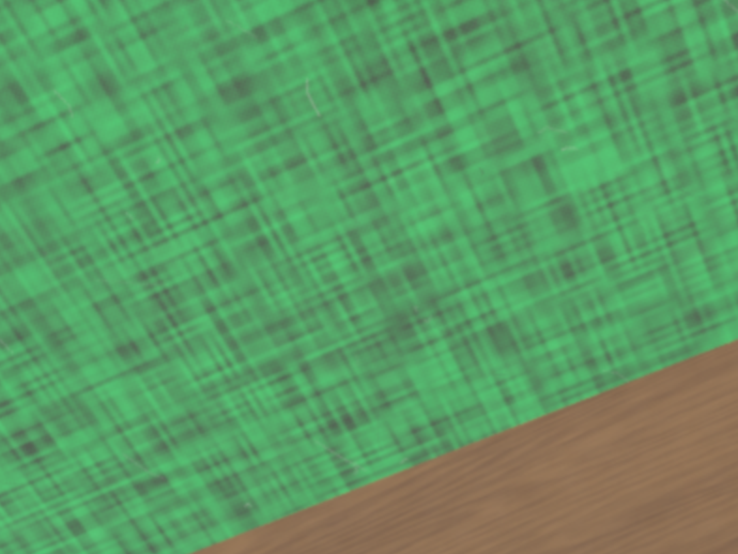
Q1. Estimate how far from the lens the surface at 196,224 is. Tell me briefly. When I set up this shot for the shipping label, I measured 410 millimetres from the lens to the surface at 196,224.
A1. Relative to the camera, the surface at 196,224 sits at a depth of 410 millimetres.

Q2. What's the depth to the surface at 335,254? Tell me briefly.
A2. Relative to the camera, the surface at 335,254 sits at a depth of 417 millimetres.

